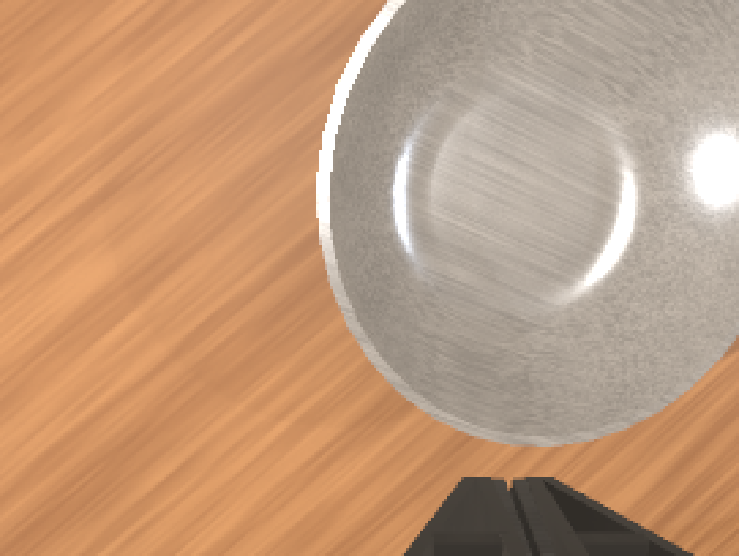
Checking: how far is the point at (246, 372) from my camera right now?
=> approximately 24.2 centimeters
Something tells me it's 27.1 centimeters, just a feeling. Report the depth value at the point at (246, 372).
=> approximately 24.2 centimeters
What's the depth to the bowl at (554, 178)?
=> approximately 25.7 centimeters
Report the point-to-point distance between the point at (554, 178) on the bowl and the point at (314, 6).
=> approximately 8.7 centimeters
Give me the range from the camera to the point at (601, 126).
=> approximately 25.9 centimeters
